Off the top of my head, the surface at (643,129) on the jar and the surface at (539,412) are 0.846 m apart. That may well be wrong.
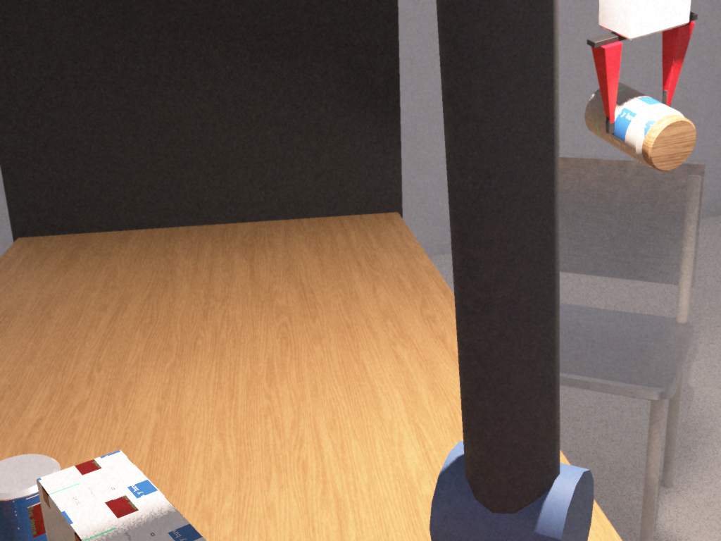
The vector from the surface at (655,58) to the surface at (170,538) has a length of 4.202 m.
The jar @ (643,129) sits 0.881 m from the camera.
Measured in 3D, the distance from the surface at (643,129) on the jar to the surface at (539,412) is 0.395 m.
